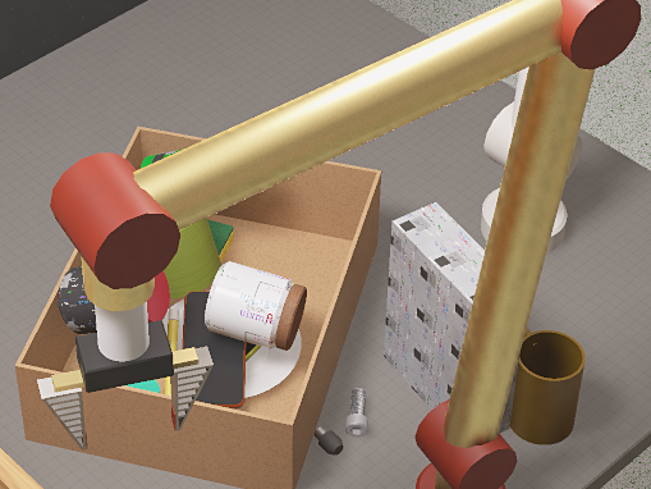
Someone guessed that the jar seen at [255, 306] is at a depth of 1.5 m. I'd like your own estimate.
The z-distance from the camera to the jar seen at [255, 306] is 1.94 m.
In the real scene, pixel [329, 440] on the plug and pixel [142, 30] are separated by 0.79 m, point to point.
